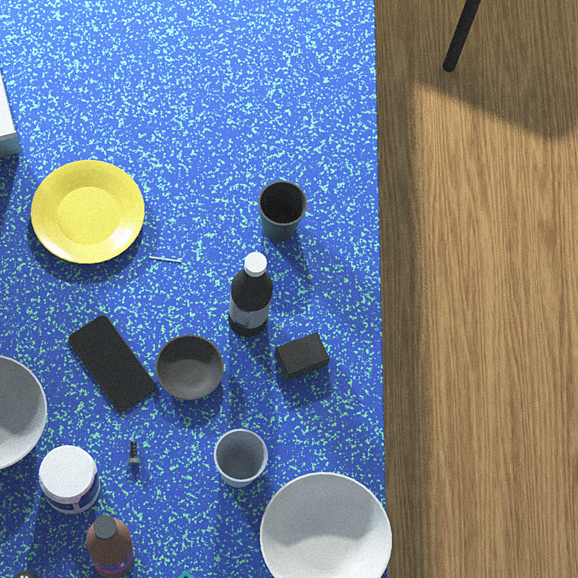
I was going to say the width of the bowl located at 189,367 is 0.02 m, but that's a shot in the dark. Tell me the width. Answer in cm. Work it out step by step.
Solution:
Distance ≈ 199.5 cm
Opposite edges: (155, 367), (223, 367)
Apparent span = 223 - 155 = 68 px
Focal length ≈ 1330 px
Real span = distance · apparent span / focal length = 199.5 · 68 / 1330 = 10.2 cm
